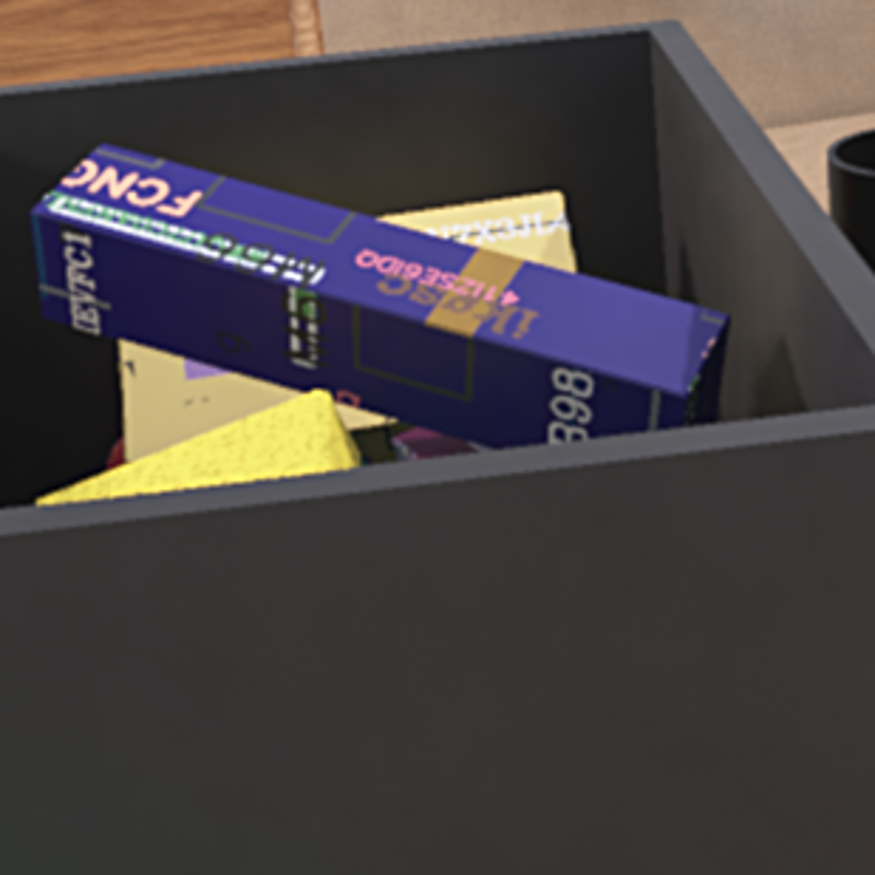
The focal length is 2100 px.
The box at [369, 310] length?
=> 19.9 centimetres
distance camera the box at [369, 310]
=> 56.8 centimetres
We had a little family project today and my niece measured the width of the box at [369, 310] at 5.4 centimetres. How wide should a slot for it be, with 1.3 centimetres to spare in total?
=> 6.7 centimetres
